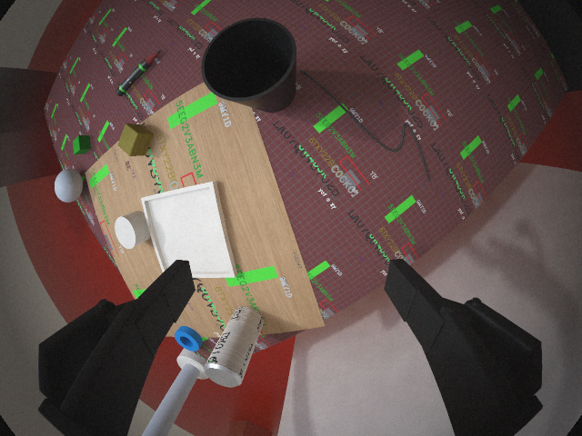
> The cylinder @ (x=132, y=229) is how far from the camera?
Roughly 28.4 cm
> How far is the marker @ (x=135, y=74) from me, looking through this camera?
Roughly 24.3 cm
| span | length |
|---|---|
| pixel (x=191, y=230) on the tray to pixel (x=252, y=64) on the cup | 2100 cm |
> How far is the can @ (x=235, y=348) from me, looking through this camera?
Roughly 24.7 cm
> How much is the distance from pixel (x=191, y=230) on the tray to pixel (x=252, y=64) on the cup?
About 24.8 cm, going by the photo. Is 2100 cm a typo?
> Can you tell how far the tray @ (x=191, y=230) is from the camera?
Roughly 31.2 cm
